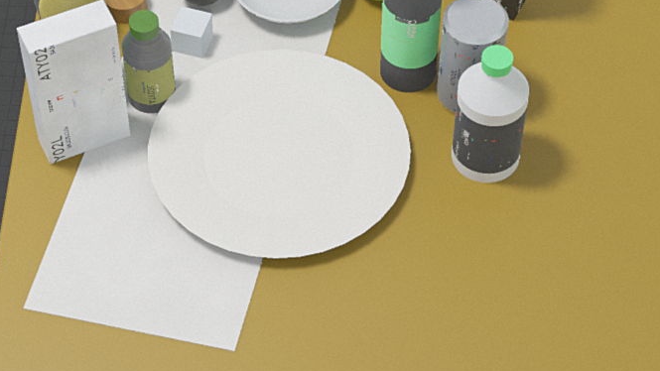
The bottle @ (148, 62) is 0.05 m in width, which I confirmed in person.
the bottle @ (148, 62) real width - 0.05 m.
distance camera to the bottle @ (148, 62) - 1.92 m.
